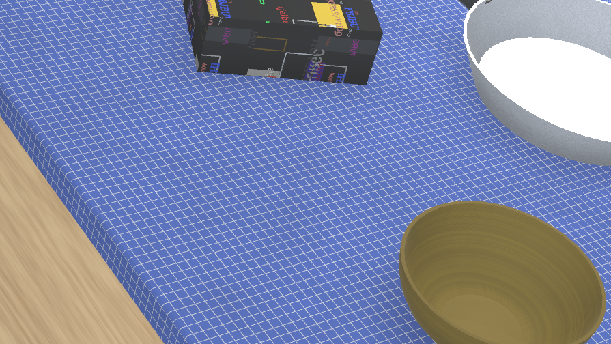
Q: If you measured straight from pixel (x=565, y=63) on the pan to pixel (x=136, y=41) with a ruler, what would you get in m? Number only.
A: 0.42
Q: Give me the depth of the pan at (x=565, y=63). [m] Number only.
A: 1.48
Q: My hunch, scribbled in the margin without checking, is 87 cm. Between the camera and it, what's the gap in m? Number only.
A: 1.48
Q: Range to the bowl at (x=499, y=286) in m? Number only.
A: 1.2
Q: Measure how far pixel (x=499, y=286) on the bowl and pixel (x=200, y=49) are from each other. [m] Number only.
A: 0.34
